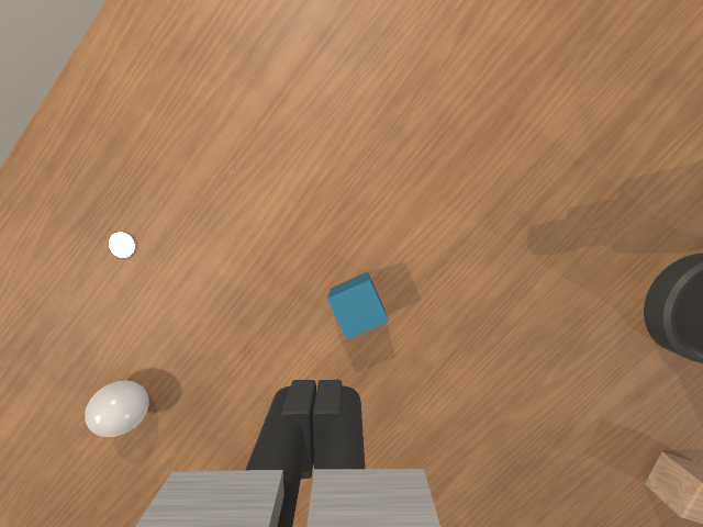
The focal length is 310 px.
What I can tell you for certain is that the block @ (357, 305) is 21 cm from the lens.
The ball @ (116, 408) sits 22.1 cm from the camera.
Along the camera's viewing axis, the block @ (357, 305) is 21 cm out.
